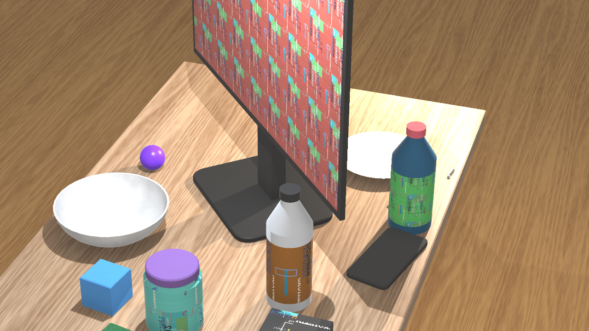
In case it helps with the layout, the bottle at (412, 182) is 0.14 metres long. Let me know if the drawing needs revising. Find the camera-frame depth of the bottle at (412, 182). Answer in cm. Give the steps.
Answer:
True size ≈ 14.0 cm, as given
Opposite edges: (409, 232), (416, 121)
Size in pixels = √((416 − 409)² + (232 − 121)²) = 111 px
Focal length ≈ 1270 px
Depth = focal length × true size ÷ size in pixels = 1270 × 14.0 ÷ 111 = 160.2 cm
